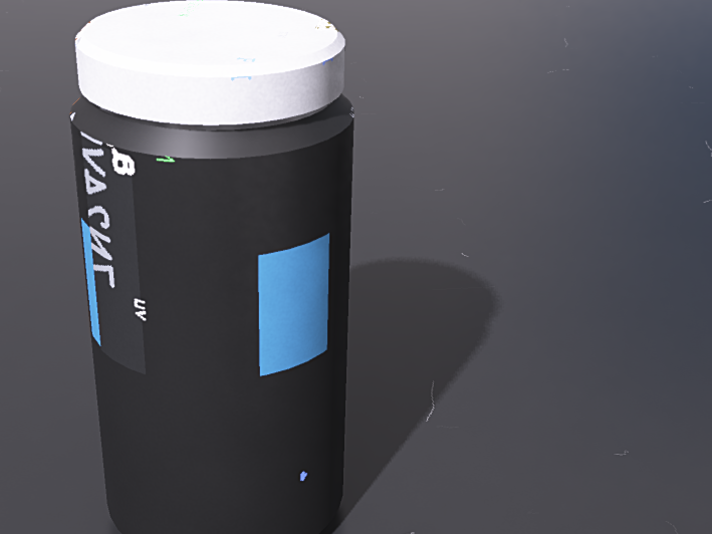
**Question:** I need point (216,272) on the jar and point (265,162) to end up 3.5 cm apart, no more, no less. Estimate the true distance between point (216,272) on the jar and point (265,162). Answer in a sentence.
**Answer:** From point (216,272) on the jar to point (265,162) it is 3 cm.

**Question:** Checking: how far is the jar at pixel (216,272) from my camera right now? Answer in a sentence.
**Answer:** Relative to the camera, the jar at pixel (216,272) sits at a depth of 26.1 cm.

